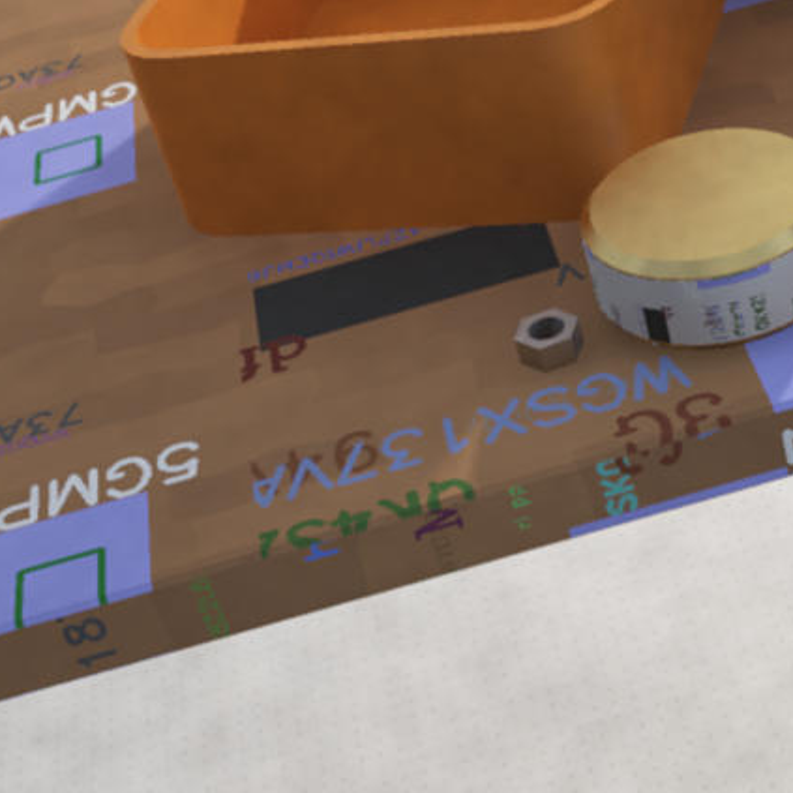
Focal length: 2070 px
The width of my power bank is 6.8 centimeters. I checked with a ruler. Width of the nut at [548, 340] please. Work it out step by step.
Depth: about 67.4 cm
Edge pixels: (518, 351), (579, 330)
Apparent span = sqrt((579 - 518)^2 + (351 - 330)^2) = 65 px
Actual span = depth * apparent span / focal length = 67.4 * 65 / 2070 = 2.1 cm
